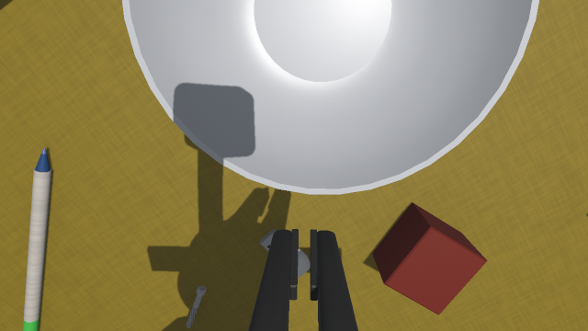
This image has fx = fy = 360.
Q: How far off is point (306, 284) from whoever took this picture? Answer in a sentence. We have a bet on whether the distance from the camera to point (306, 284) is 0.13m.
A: I'd say 0.251m.
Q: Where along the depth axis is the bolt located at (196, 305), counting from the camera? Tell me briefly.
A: 0.251m.
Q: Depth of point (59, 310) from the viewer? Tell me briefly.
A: About 0.259m from the camera.
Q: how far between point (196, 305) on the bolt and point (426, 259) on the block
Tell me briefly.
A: About 0.156m apart.
